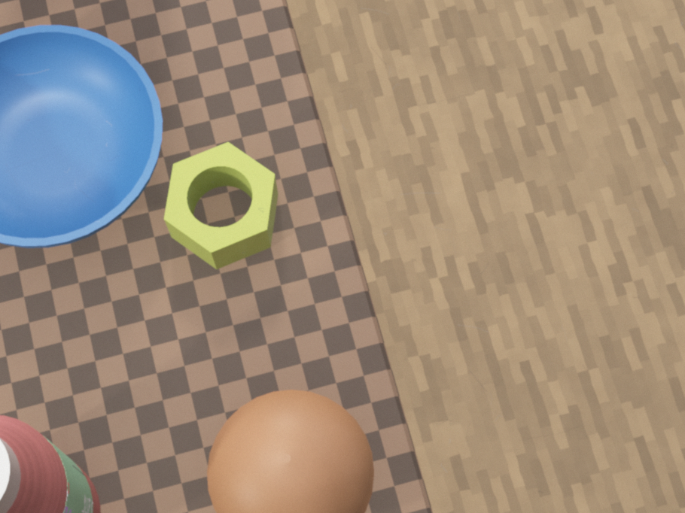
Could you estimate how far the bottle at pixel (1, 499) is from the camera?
15.5 inches
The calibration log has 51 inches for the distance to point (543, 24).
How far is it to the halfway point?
25.5 inches
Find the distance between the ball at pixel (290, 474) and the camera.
17.1 inches
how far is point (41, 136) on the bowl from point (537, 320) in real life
29 inches
